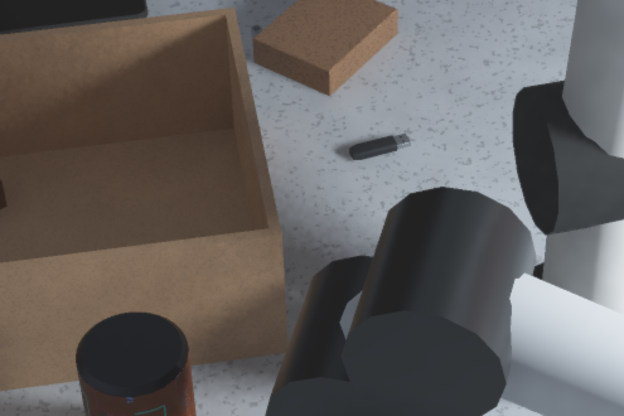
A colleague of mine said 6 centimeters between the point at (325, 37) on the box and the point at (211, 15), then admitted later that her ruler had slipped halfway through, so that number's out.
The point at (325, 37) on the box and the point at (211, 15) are 15 centimeters apart.
